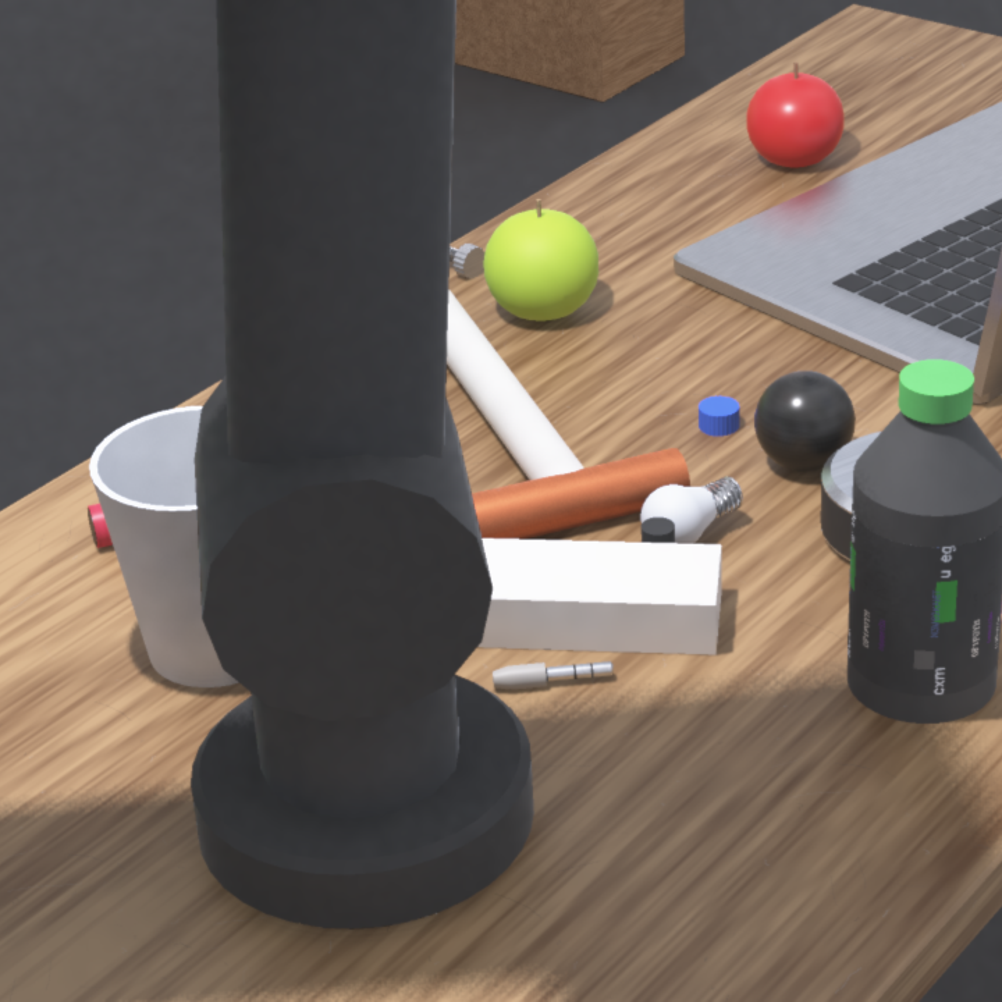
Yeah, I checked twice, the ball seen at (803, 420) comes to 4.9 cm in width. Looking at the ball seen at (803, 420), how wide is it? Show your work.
Actual size ≈ 4.9 cm (your figure)
So the width is 4.9 cm.
